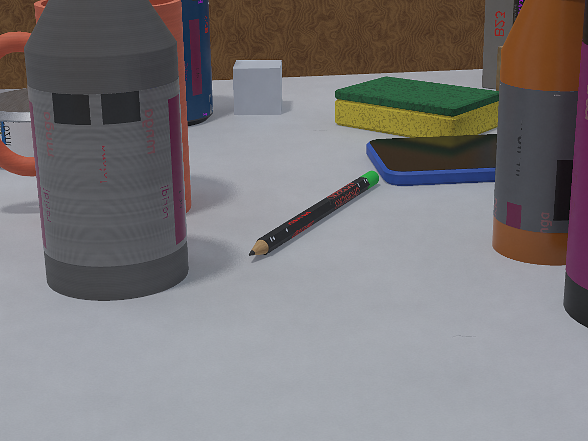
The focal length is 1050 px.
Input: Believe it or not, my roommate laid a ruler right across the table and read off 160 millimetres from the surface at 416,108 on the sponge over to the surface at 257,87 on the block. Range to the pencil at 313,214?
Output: 631 millimetres
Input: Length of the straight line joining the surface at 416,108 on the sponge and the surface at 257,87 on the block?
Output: 160 millimetres
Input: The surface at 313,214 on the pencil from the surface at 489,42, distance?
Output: 440 millimetres
